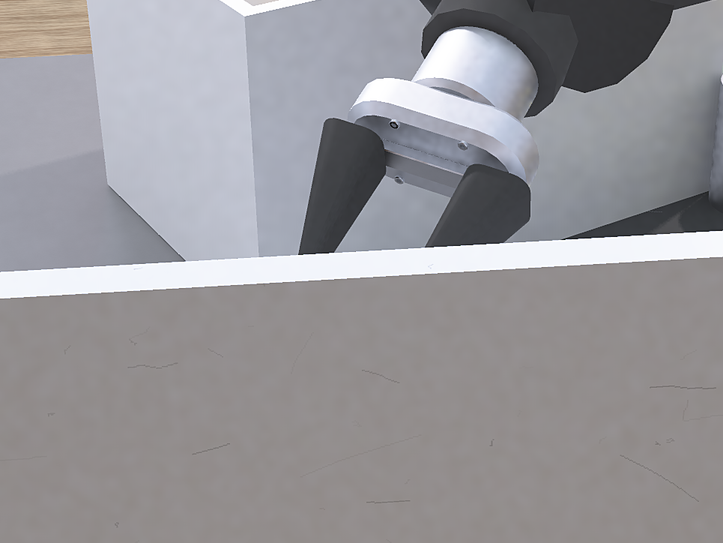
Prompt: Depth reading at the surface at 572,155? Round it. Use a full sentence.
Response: The camera is separated from the surface at 572,155 by 42 inches.

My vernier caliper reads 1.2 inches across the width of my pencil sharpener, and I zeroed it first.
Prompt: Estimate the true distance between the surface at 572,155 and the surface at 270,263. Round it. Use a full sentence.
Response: A straight line from the surface at 572,155 to the surface at 270,263 would be 20 inches long.

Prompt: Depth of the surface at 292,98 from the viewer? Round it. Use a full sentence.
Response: The surface at 292,98 sits 37 inches from the camera.

